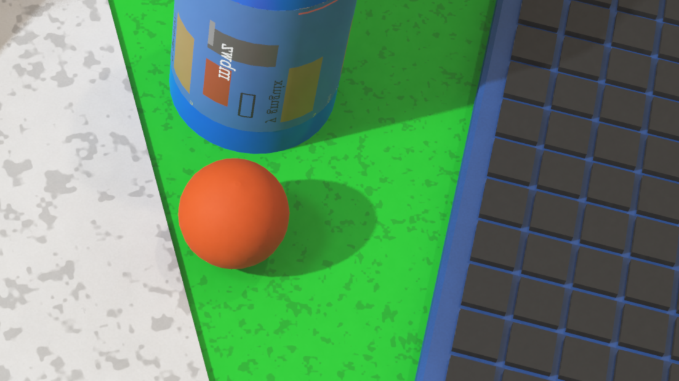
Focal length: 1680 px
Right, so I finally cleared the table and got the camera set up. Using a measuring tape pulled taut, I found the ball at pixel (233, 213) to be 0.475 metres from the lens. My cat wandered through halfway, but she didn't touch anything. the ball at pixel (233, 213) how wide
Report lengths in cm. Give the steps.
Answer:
Distance from the camera = 47.5 cm (as stated)
Endpoints: (178, 213), (289, 213)
Size in the image = 289 - 178 = 111 px
Actual size = distance from the camera * size in the image / focal length = 47.5 * 111 / 1680 = 3.1 cm
